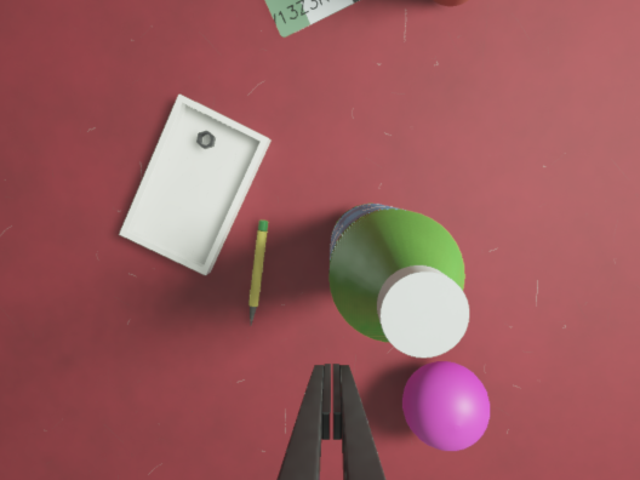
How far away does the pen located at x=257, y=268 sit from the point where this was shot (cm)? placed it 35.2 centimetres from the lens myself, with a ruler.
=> From what you told me, 35.2 centimetres.
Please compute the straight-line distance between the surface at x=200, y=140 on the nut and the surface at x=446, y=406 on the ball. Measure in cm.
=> I get 27.6 centimetres.
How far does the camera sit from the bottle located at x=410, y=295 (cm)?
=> 14.3 centimetres from the camera.
